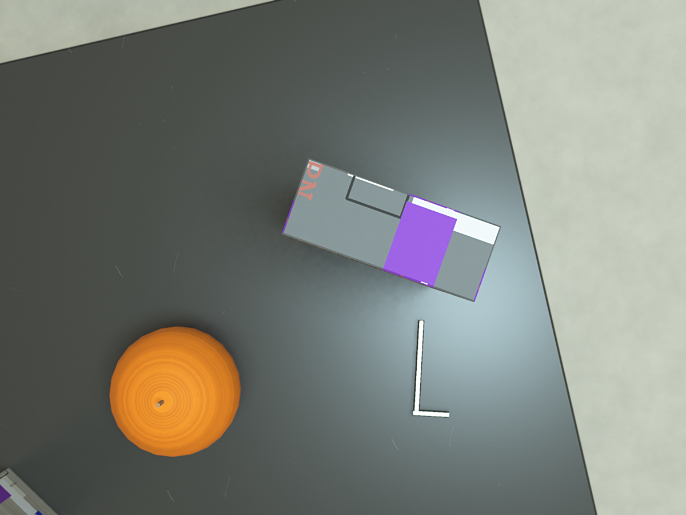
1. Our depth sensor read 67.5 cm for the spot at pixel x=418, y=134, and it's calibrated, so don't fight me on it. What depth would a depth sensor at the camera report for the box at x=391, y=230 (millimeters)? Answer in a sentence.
The camera depth at the box at x=391, y=230 is 452mm.
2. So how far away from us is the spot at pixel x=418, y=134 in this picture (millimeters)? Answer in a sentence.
The z-distance from the camera to the spot at pixel x=418, y=134 is 675mm.
